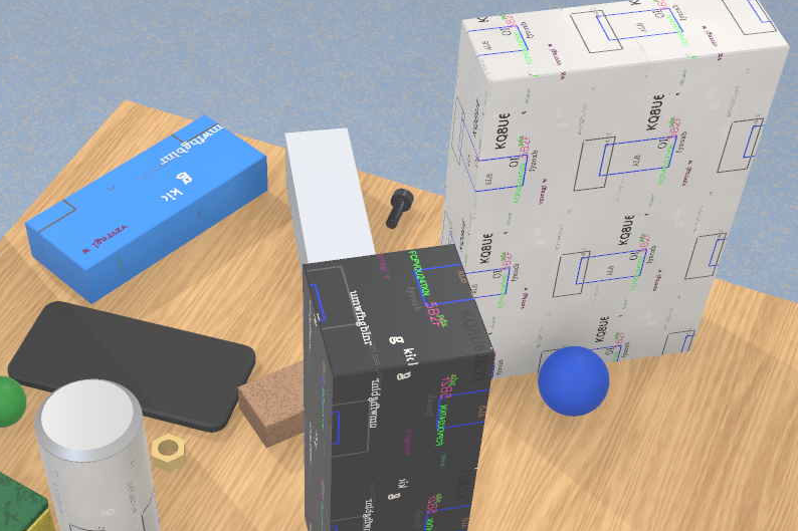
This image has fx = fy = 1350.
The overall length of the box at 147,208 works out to 16.6 cm.
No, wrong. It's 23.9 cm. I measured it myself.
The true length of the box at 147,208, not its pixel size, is 23.9 cm.
